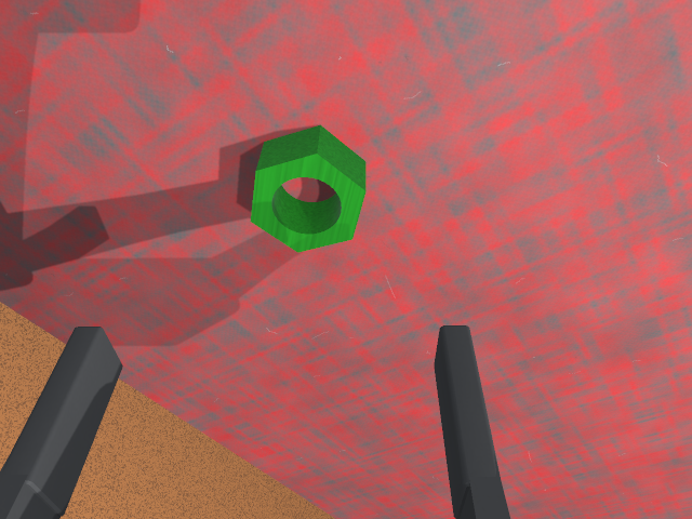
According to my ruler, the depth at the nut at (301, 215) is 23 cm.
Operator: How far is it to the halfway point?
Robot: 11.5 cm.
